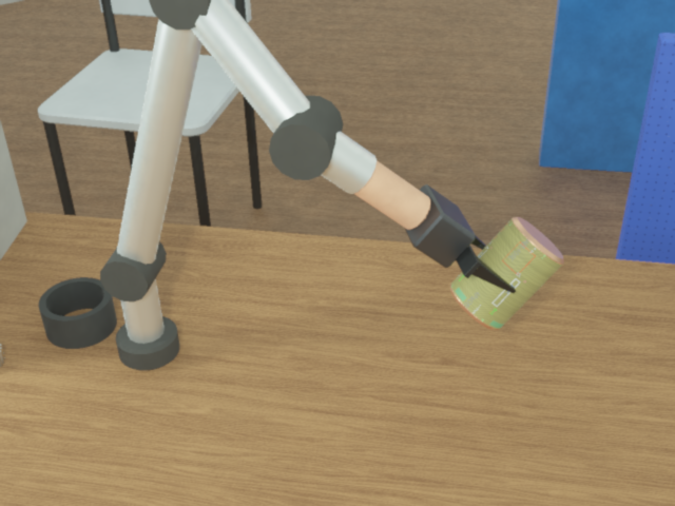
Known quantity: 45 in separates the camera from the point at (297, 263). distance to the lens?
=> 45 in
